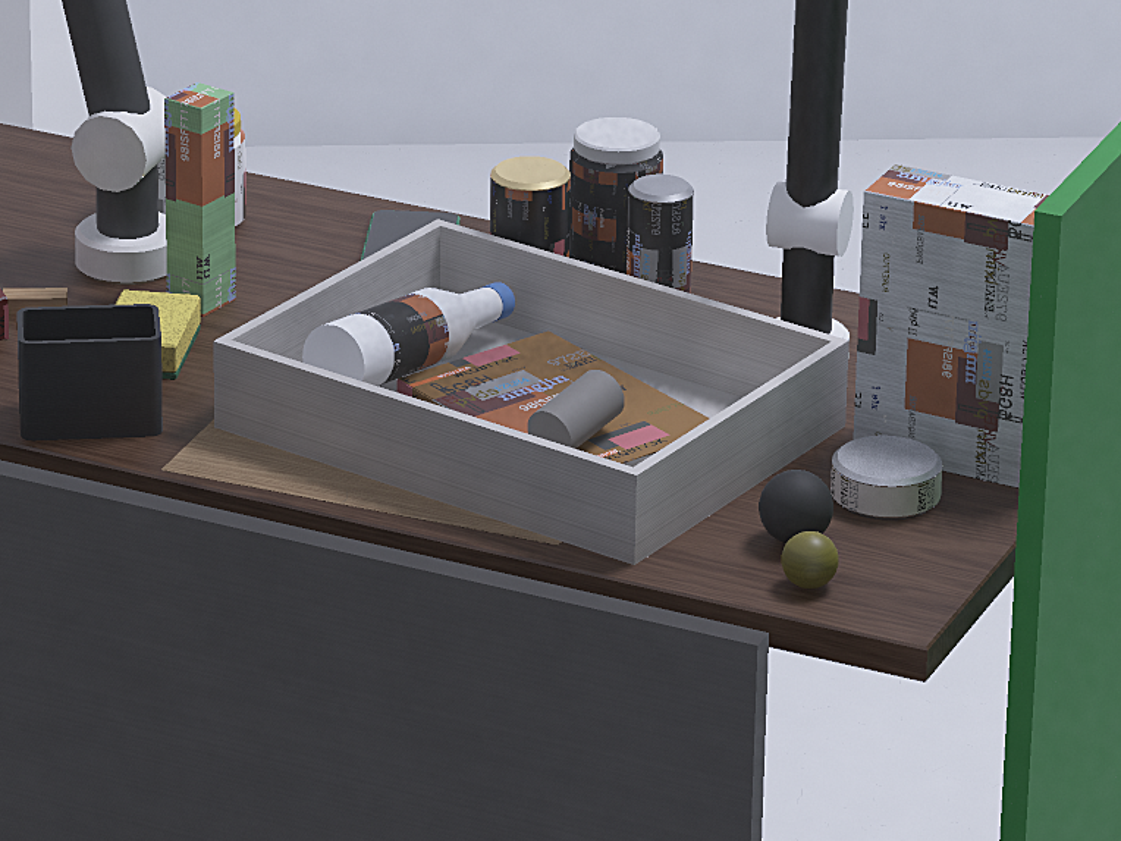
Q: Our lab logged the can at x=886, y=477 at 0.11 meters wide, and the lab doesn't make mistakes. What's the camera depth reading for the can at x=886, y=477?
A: roughly 5.46 meters
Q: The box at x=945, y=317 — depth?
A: roughly 5.52 meters
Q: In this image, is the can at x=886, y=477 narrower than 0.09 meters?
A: no
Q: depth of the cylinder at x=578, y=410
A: roughly 5.49 meters
